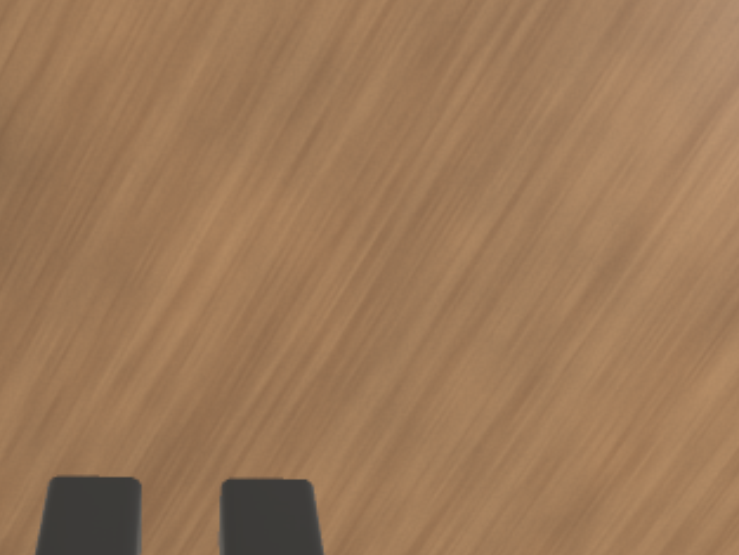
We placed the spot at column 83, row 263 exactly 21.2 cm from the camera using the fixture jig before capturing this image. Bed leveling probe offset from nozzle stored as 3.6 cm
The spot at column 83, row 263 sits 21.2 cm from the camera.
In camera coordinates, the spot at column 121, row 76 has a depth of 20.5 cm.
